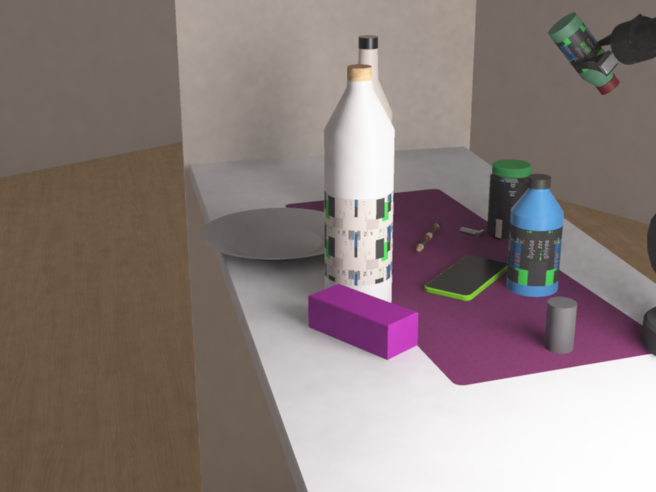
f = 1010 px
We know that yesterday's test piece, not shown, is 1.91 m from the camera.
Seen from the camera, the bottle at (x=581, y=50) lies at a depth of 1.36 m.
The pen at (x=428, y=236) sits 1.54 m from the camera.
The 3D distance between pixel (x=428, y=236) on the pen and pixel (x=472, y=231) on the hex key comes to 0.08 m.
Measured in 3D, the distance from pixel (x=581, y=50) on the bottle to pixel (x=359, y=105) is 0.35 m.
